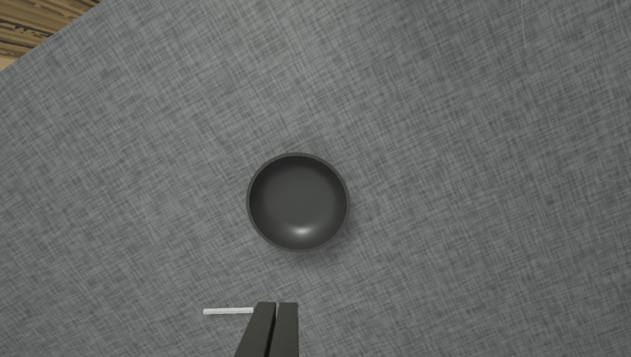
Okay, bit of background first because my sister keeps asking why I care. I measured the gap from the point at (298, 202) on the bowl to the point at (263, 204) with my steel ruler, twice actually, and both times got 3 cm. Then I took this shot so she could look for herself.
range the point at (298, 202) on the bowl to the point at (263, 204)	3 cm.
